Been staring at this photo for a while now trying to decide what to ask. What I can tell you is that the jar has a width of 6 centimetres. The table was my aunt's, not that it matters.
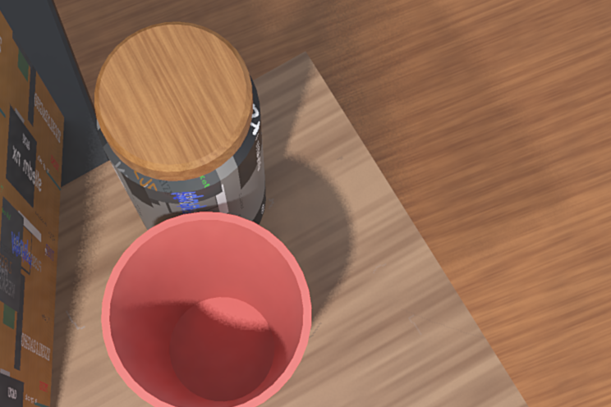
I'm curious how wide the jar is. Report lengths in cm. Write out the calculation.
Real size ≈ 6.0 cm (given)
There's nothing to calculate: the width is 6.0 cm.
